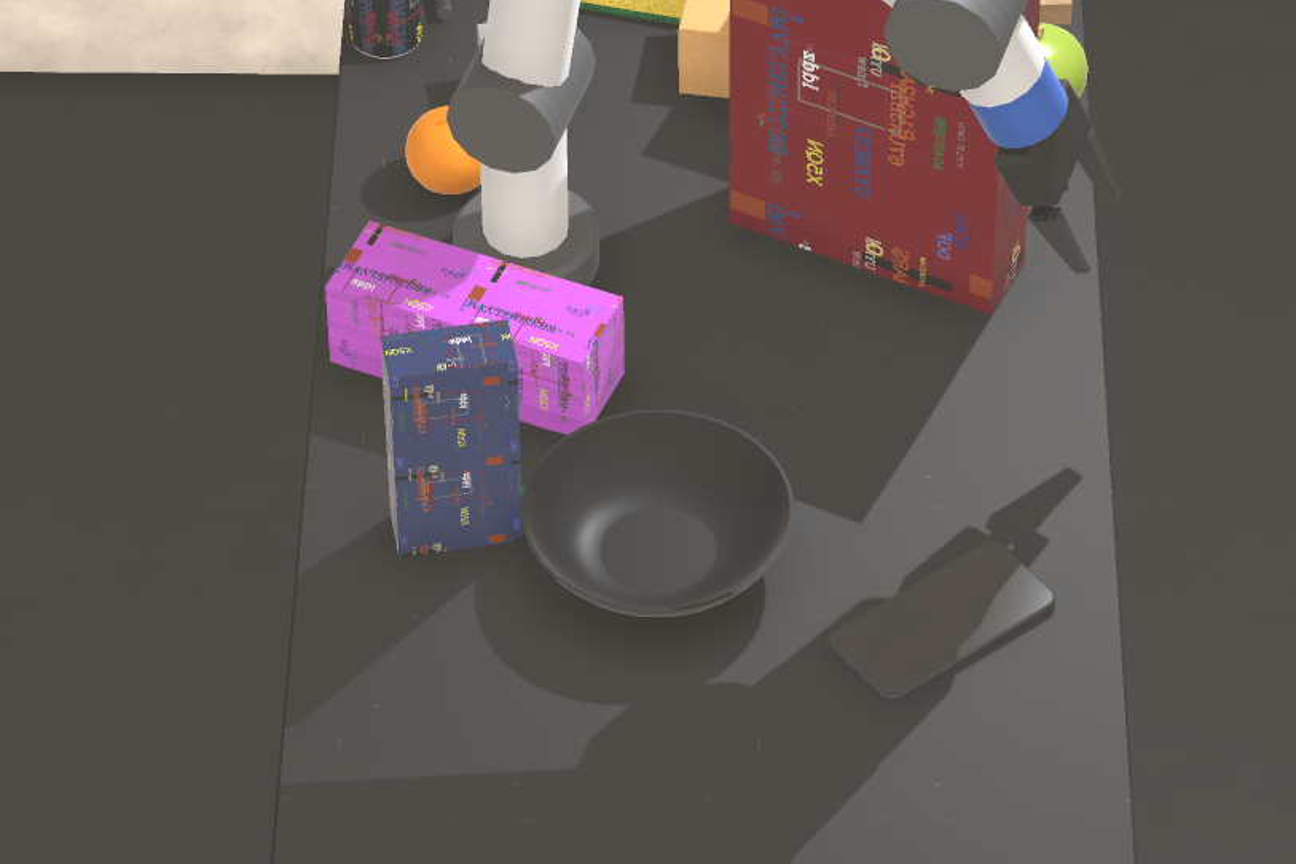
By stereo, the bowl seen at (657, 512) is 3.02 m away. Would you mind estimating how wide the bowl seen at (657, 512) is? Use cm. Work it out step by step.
Distance from the camera = 302.0 cm, as given
Endpoints: (522, 513), (793, 513)
Span in pixels = 793 - 522 = 271 px
Focal length ~ 5370 px
Real span = distance from the camera * span in pixels / focal length = 302.0 * 271 / 5370 = 15.2 cm
